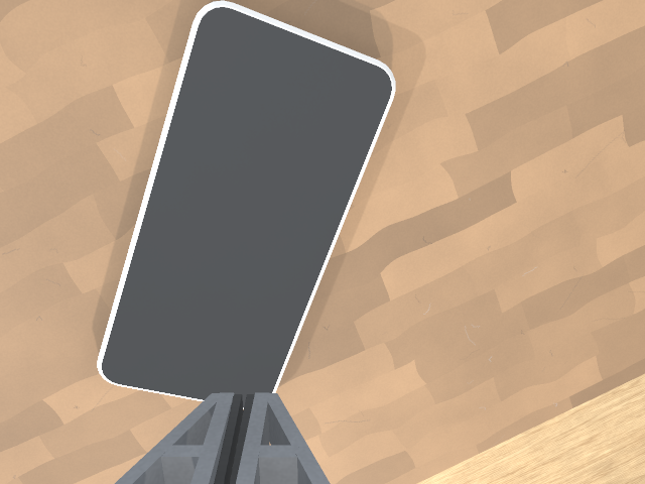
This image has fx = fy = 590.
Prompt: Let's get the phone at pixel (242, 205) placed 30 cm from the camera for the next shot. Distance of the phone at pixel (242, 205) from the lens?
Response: 22.5 cm

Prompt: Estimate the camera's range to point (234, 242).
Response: 23 cm

